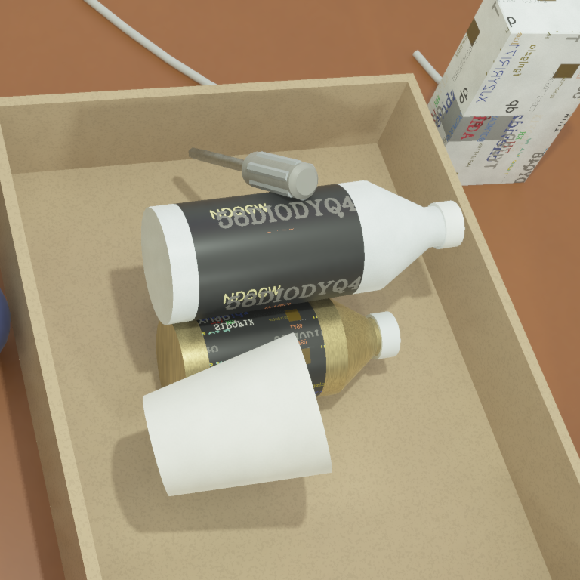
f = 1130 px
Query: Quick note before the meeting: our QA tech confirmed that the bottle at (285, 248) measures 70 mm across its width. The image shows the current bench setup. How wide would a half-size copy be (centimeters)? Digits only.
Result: 3.5
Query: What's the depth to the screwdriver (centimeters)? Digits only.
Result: 76.8
